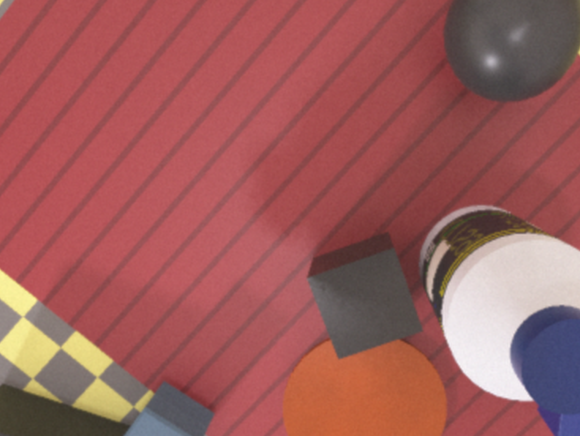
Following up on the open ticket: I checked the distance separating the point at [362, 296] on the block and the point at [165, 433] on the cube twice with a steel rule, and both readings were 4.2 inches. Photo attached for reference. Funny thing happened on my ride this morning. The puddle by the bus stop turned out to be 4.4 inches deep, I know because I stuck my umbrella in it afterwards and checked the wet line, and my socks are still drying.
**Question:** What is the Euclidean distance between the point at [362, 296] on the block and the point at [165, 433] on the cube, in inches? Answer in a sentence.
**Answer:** A straight line from the point at [362, 296] on the block to the point at [165, 433] on the cube would be 4.2 inches long.

